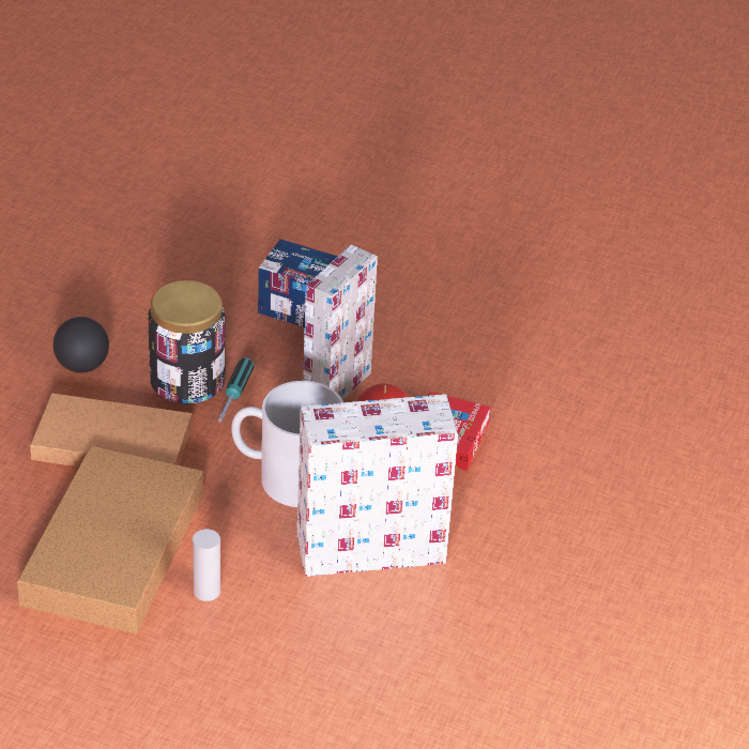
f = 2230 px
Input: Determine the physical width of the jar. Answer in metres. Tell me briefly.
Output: 0.09 metres wide.
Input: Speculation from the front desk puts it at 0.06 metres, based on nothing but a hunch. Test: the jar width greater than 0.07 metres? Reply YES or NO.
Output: YES
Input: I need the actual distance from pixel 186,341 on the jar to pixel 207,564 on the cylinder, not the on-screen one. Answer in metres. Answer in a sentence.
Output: The distance is about 0.31 metres.
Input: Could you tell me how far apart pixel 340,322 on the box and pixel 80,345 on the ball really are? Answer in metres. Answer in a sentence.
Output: My estimate is 0.31 metres.
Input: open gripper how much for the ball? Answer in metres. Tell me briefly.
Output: 0.07 metres wide.
